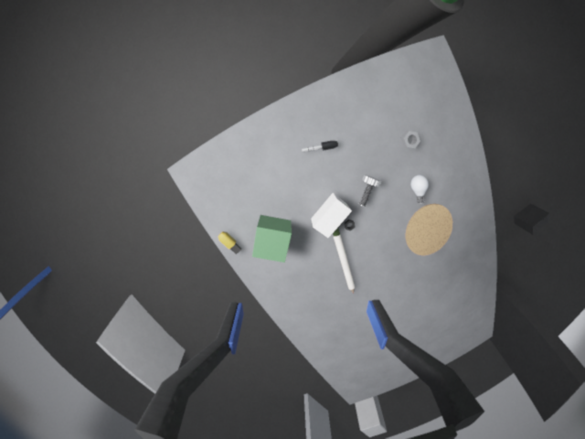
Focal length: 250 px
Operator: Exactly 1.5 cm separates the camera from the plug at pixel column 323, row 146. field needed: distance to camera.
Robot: I think there's been a mix-up: it looks like 35 cm, not 1.5 cm.
